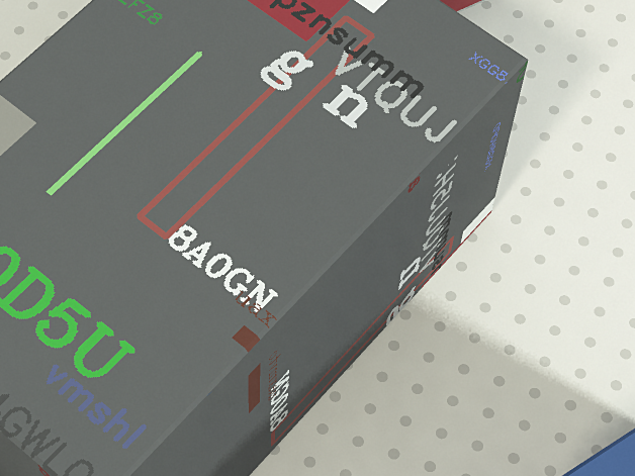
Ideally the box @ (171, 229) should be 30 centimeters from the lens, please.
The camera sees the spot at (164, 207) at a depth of 32.5 centimeters.
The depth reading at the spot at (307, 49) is 34.4 centimeters.
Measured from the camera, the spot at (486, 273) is 39.3 centimeters away.
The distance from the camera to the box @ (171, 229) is 32.3 centimeters.
